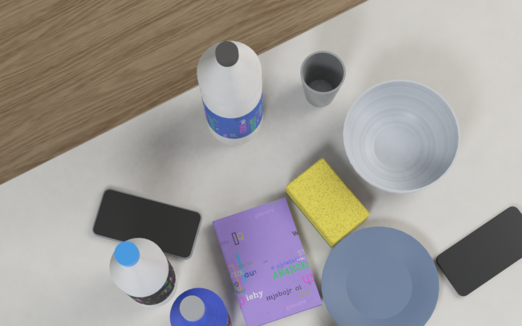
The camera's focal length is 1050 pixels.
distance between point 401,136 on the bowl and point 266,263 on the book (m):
0.29
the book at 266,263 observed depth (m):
1.58
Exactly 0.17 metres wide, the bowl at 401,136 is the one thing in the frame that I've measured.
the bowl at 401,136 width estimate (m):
0.17
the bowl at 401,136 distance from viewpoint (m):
1.6
